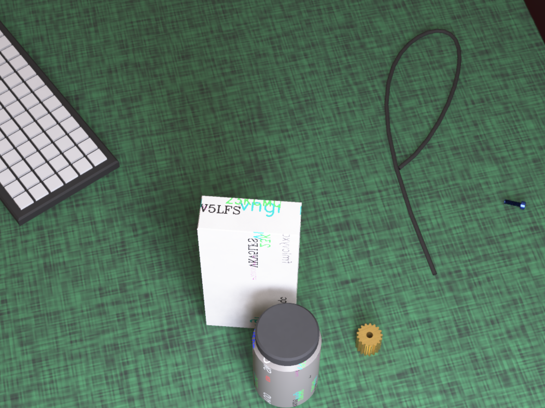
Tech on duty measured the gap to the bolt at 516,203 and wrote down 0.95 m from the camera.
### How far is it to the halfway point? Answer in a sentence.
Going by the figure you gave, it's 0.475 m.

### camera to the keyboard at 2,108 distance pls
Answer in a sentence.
Relative to the camera, the keyboard at 2,108 sits at a depth of 0.994 m.

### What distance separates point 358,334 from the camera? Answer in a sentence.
Relative to the camera, point 358,334 sits at a depth of 0.871 m.

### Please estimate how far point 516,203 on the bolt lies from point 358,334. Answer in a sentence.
A straight line from point 516,203 on the bolt to point 358,334 would be 0.187 m long.

